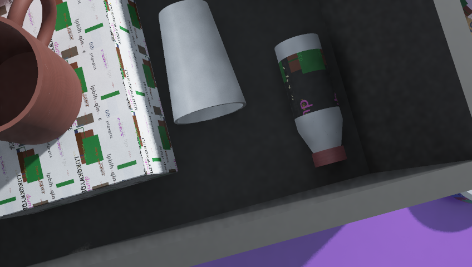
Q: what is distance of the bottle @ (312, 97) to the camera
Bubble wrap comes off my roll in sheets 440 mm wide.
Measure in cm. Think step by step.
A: Actual size: about 11.8 cm
Endpoints: (295, 37), (331, 163)
Size in pixels = sqrt((331 - 295)^2 + (163 - 37)^2) = 131 px
Focal length: about 480 px
Distance from the camera = focal length * actual size / size in pixels = 480 * 11.8 / 131 = 43.2 cm
